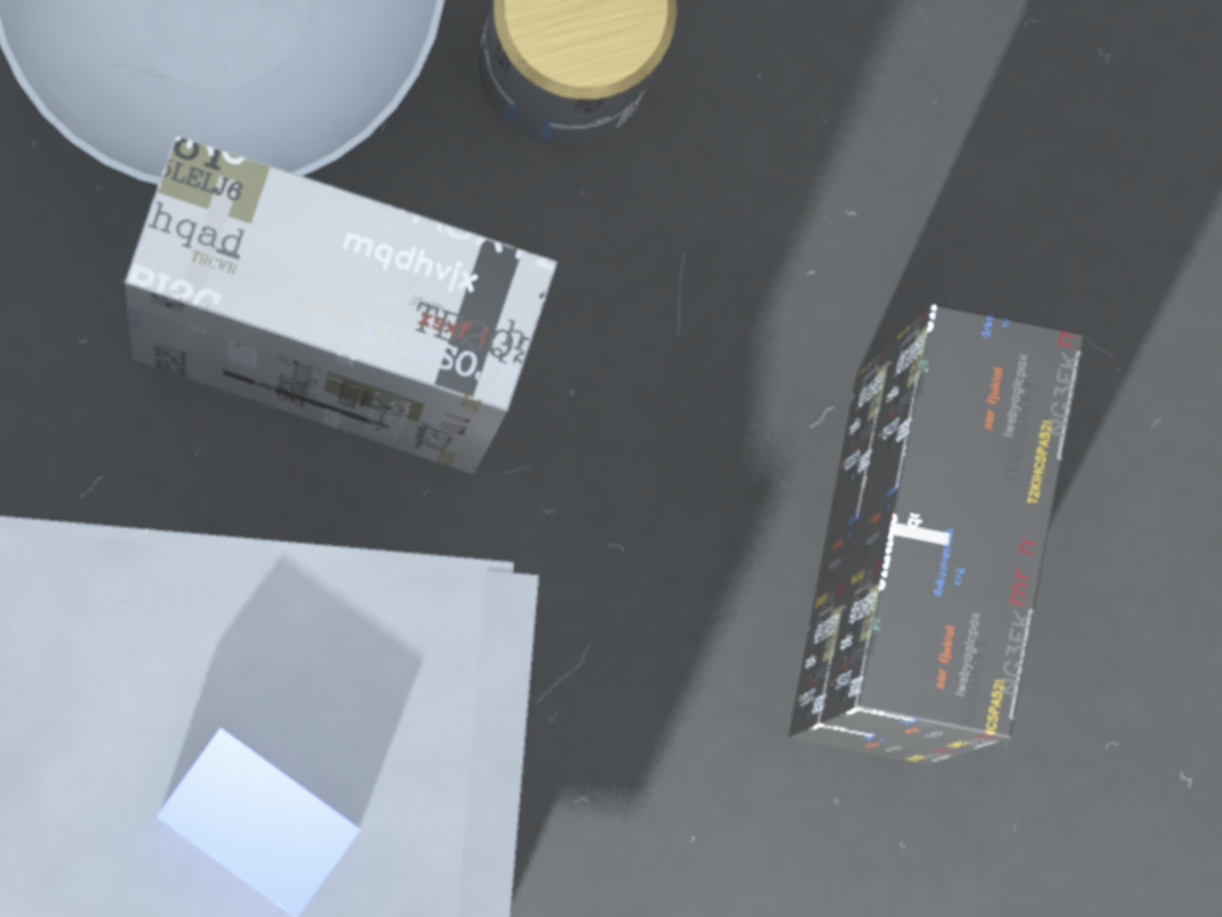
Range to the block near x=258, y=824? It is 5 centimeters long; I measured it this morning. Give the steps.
Physical size ~ 5.0 cm (given)
Opposite edges: (188, 772), (327, 873)
Apparent size = sqrt((327 - 188)**2 + (873 - 772)**2) = 172 px
Focal length ~ 4410 px
Distance from the camera = focal length * physical size / apparent size = 4410 * 5.0 / 172 = 128.2 cm
